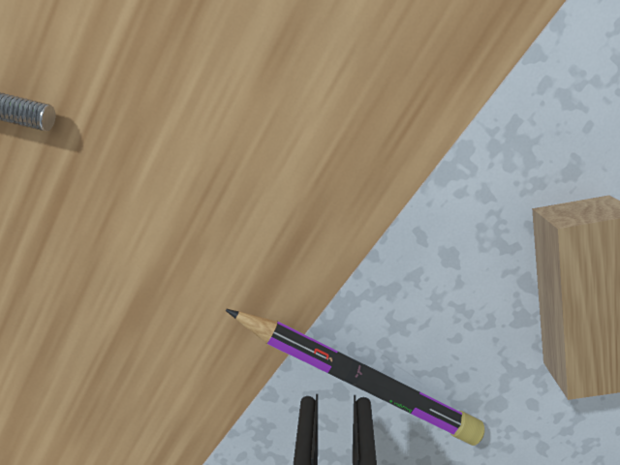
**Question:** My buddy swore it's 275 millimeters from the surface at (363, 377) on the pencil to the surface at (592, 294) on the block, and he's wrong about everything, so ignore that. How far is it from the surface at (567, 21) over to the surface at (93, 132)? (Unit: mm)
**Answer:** The segment joining the surface at (567, 21) and the surface at (93, 132) has a length of 138 millimeters.

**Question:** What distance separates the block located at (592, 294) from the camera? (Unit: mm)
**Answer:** Relative to the camera, the block located at (592, 294) sits at a depth of 141 millimeters.

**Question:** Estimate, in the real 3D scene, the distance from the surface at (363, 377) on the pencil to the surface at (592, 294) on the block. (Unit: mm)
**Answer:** Measured point to point, the surface at (363, 377) on the pencil and the surface at (592, 294) on the block are 72 millimeters apart.

